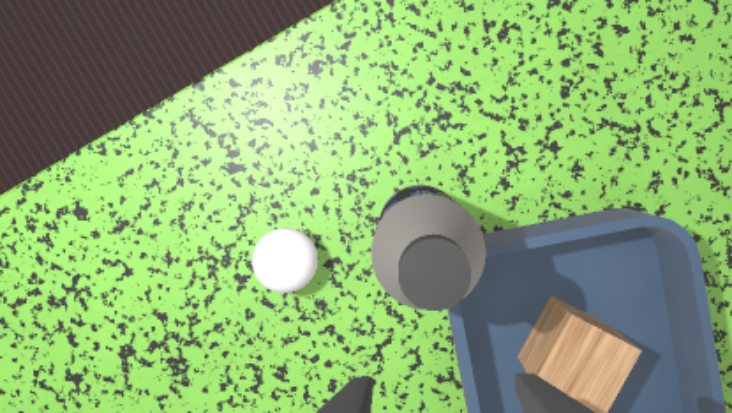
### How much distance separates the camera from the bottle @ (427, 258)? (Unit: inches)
About 9.4 inches

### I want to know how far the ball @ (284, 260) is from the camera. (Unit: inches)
About 14.7 inches

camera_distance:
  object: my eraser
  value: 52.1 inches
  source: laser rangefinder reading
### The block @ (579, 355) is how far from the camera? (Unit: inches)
About 14 inches

